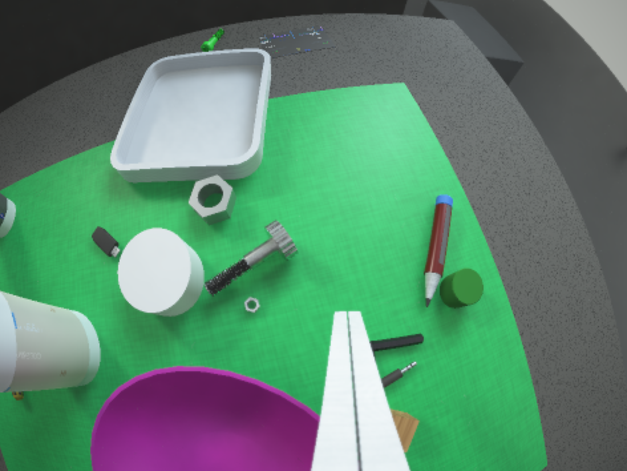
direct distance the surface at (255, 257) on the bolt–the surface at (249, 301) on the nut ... 3.3 cm
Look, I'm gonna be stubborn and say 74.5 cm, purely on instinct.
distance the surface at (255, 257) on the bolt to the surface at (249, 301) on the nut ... 3.3 cm
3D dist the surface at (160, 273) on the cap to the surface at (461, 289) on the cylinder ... 21.2 cm
